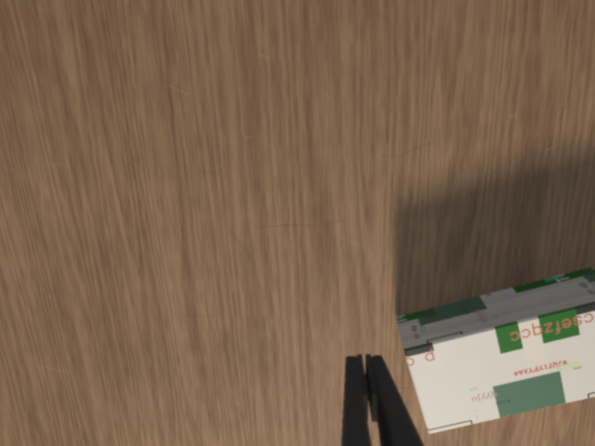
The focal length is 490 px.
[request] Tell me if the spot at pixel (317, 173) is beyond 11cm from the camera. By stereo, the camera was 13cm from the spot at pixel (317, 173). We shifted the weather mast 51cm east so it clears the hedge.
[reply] Yes.
